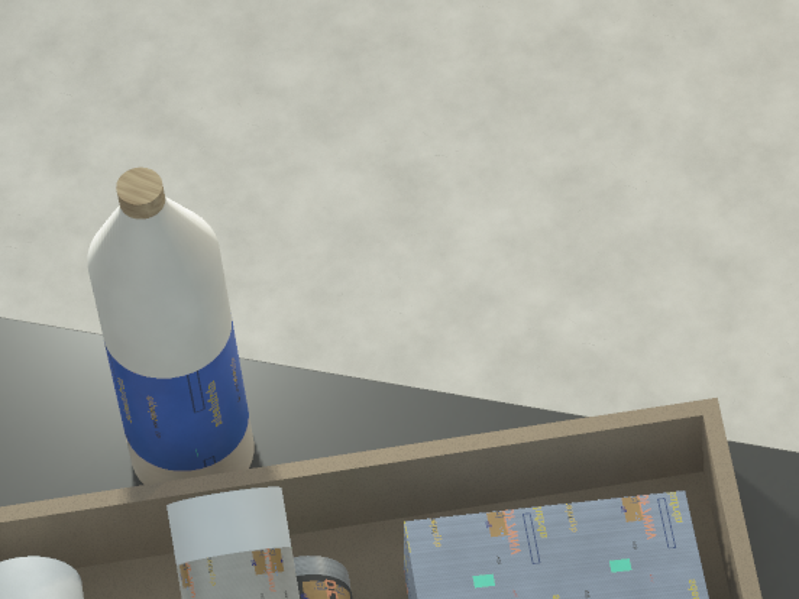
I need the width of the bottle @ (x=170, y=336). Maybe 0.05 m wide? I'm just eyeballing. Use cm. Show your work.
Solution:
Distance from the camera: about 275.7 cm
Edge pixels: (104, 334), (230, 311)
Size in the image = sqrt((230 - 104)^2 + (334 - 311)^2) = 128 px
Focal length: about 4120 px
Real size = distance from the camera * size in the image / focal length = 275.7 * 128 / 4120 = 8.6 cm
